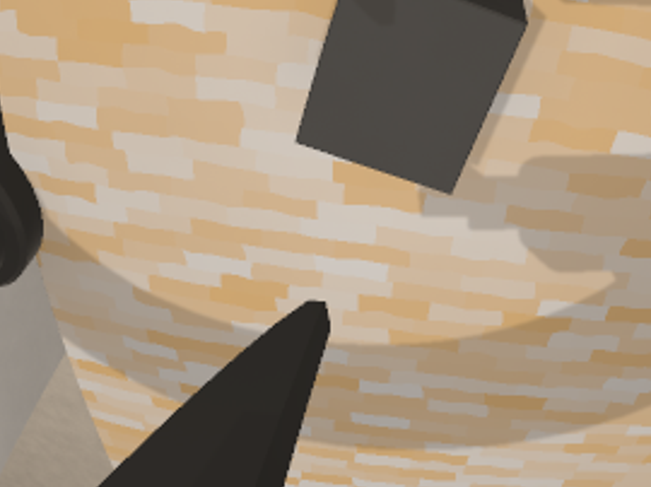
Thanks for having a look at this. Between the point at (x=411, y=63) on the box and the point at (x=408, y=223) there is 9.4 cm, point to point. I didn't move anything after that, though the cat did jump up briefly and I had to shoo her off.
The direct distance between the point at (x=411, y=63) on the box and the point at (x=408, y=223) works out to 9.4 cm.
